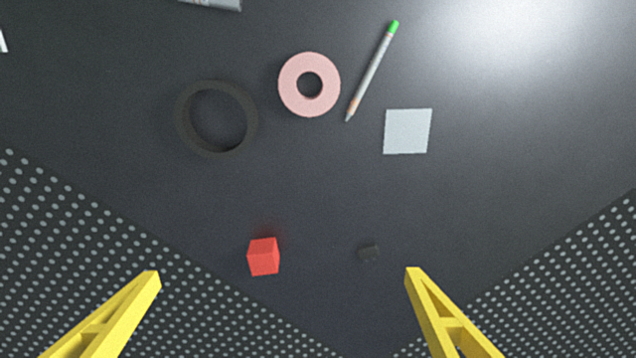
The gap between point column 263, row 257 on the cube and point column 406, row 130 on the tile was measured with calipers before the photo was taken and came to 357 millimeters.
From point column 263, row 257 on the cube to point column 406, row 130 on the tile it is 357 millimeters.
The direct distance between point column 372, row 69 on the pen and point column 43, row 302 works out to 2514 millimeters.
